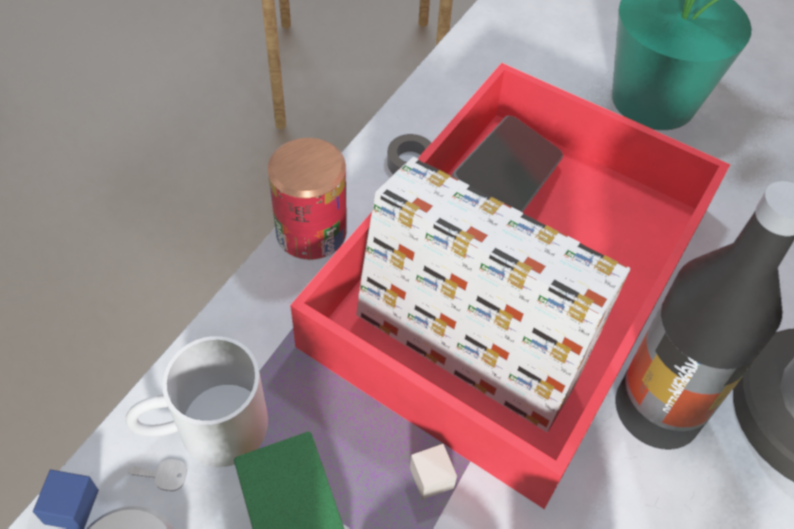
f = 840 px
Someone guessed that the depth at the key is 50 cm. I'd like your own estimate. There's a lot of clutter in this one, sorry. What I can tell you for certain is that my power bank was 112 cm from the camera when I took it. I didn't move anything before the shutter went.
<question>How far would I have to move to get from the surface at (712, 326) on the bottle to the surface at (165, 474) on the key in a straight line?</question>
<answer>45 cm</answer>
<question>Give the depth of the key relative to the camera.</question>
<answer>70 cm</answer>
